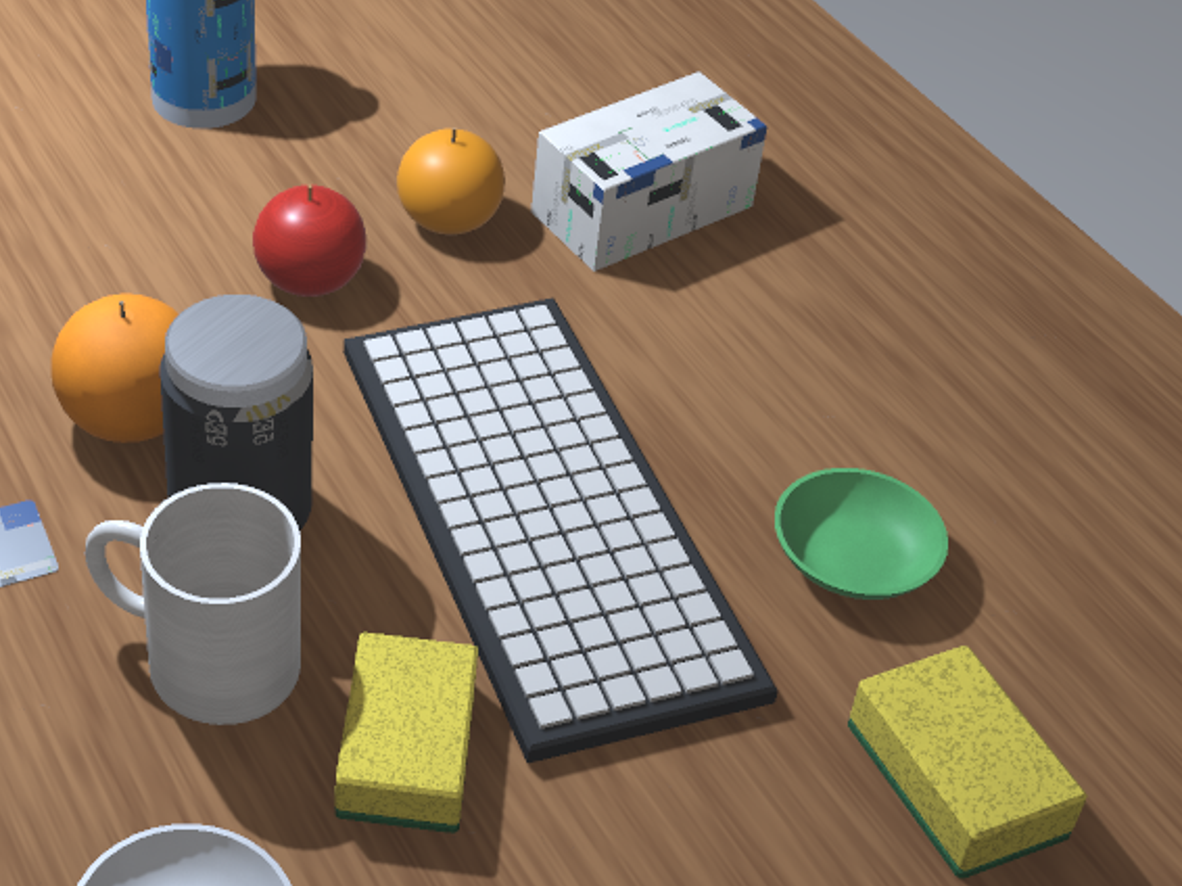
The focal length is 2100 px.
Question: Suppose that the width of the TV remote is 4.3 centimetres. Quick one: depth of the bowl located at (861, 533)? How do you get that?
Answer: Physical span ≈ 8.6 cm
Edge pixels: (777, 533), (947, 533)
Span in the image = 947 - 777 = 170 px
Depth = focal length · physical span / span in the image = 2100 · 8.6 / 170 = 106.2 cm
